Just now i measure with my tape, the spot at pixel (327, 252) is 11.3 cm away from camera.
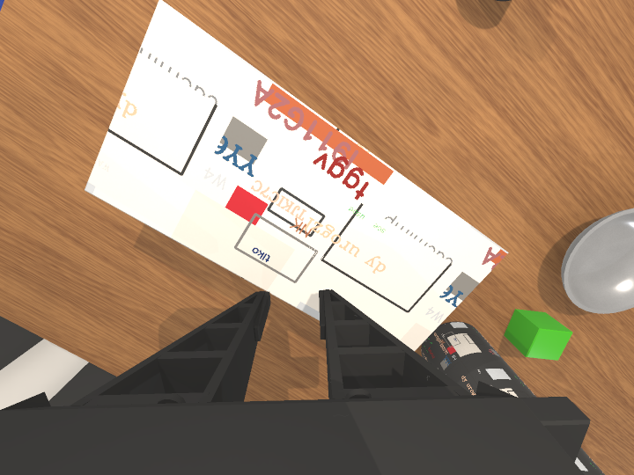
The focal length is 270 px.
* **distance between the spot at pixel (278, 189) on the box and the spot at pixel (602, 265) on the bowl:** 24.7 cm
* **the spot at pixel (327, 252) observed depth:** 11.3 cm
